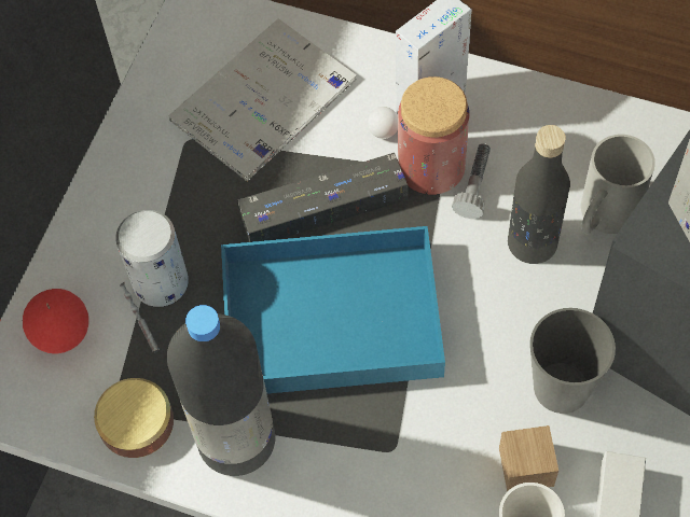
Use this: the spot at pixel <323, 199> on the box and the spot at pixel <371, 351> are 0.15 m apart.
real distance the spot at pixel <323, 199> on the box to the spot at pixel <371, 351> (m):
0.15
